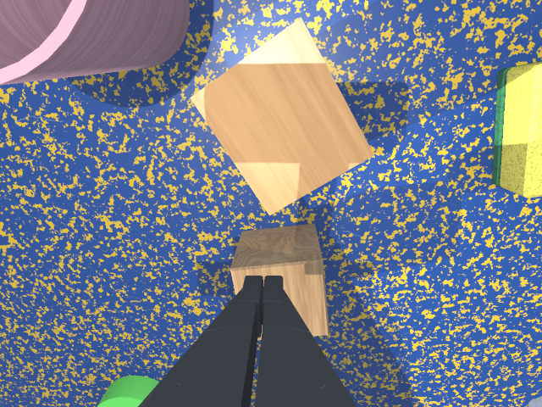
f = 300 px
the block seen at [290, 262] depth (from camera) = 0.153 m
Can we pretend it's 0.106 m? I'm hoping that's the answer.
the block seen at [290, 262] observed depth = 0.153 m
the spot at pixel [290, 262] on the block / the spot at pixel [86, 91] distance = 0.151 m
